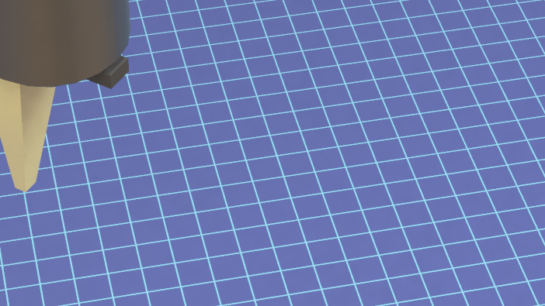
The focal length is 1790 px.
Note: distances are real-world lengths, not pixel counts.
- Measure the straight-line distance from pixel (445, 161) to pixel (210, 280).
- 29 centimeters
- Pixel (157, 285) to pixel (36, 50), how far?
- 119.5 centimeters
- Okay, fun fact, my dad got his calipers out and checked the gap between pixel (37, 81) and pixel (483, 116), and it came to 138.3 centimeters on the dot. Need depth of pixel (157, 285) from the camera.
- 168.5 centimeters
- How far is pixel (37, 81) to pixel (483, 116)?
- 138.3 centimeters
